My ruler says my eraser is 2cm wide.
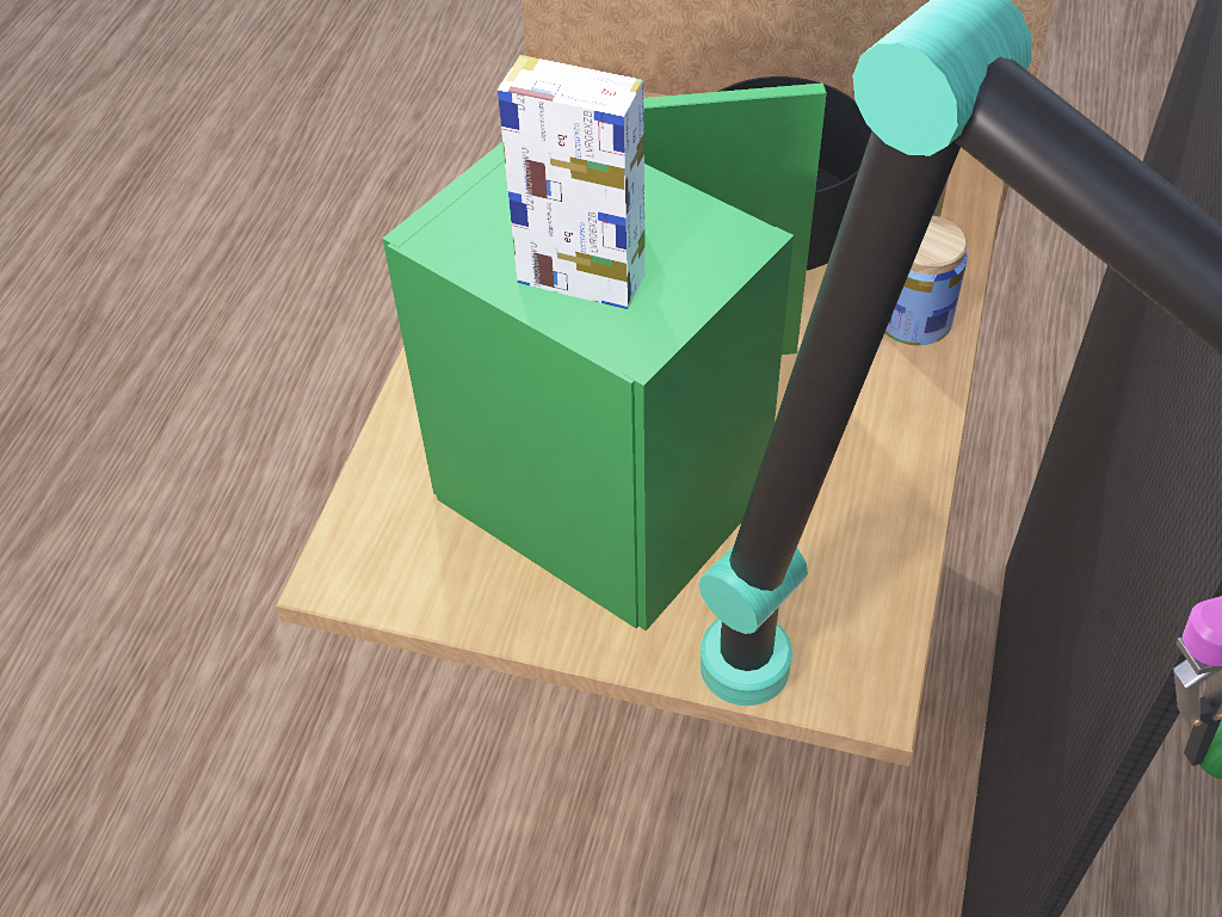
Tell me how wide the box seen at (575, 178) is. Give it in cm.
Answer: Probably around 9.8 cm.
